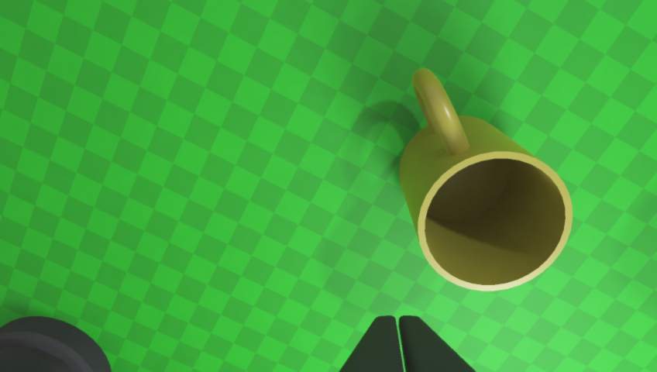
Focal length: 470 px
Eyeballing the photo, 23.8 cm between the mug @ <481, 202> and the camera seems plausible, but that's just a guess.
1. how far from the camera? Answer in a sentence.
The depth is 28 cm.
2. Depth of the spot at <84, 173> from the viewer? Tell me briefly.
Close to 28.8 cm.
